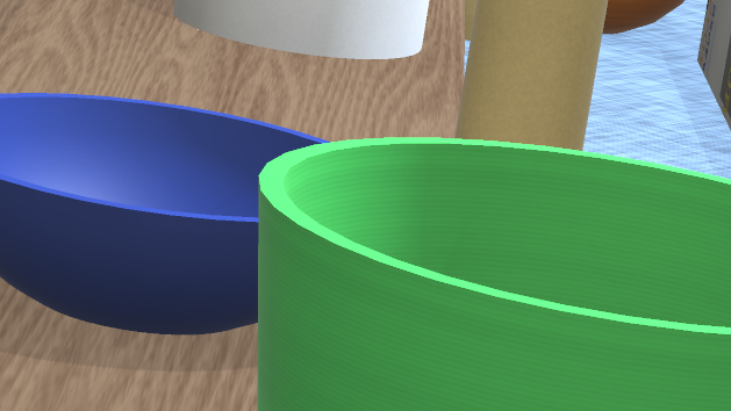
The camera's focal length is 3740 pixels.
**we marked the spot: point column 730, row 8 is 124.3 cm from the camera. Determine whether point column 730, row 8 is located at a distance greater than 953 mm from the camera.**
yes

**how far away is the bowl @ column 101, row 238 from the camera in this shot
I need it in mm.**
760 mm

